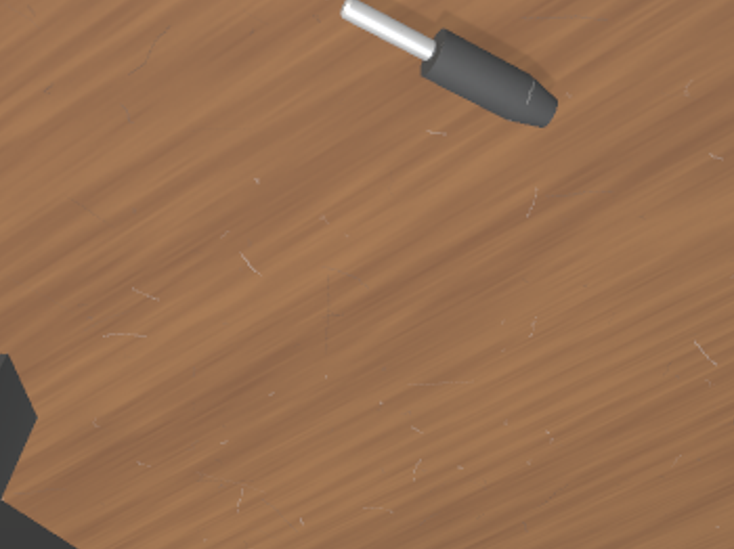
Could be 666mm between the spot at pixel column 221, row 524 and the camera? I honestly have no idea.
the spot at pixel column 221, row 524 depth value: 262mm
